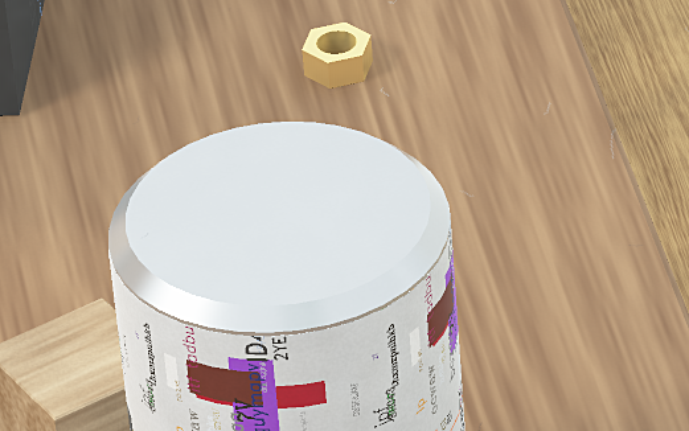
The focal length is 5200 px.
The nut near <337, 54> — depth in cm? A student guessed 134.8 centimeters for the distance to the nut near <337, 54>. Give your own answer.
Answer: About 134.4 centimeters.
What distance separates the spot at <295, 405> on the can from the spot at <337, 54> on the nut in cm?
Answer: About 25.1 centimeters.
